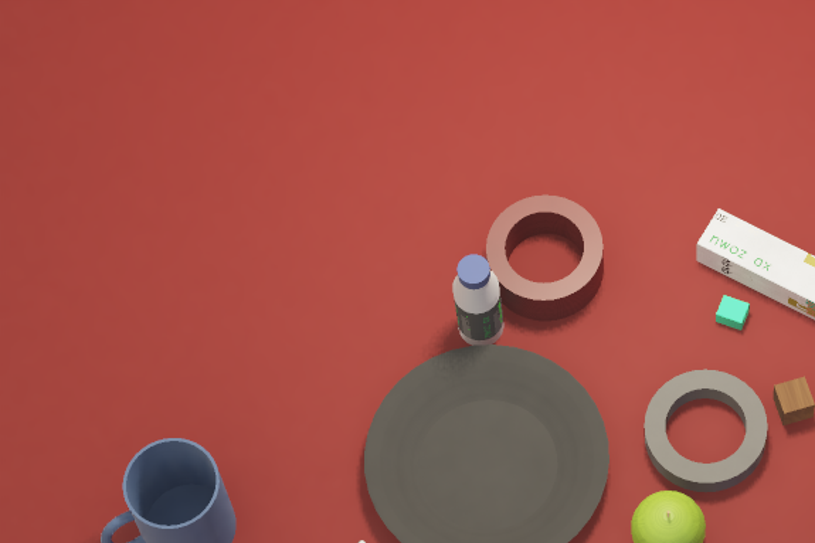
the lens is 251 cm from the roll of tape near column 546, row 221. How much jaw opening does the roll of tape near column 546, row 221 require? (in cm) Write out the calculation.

Depth = 251.0 cm (from the question)
Edges: (488, 258), (603, 258)
Size in the image = 603 - 488 = 115 px
Focal length ~ 2880 px
True size = depth * size in the image / focal length = 251.0 * 115 / 2880 = 10.0 cm
